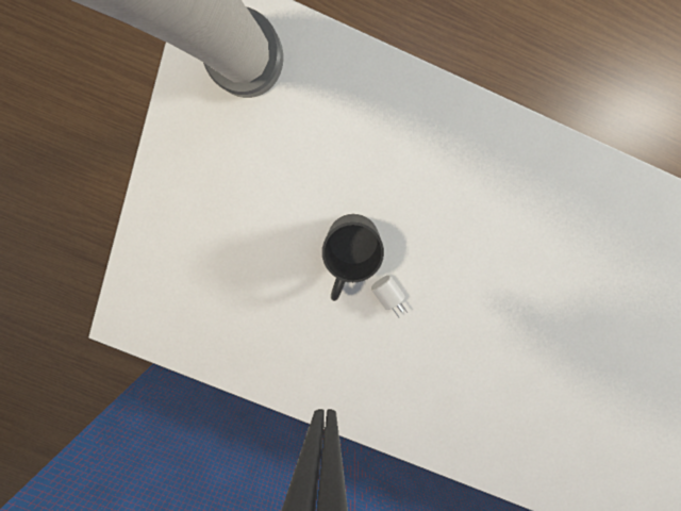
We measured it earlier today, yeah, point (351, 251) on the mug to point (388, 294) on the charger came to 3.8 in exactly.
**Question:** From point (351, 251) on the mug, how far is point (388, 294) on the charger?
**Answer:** 3.8 in

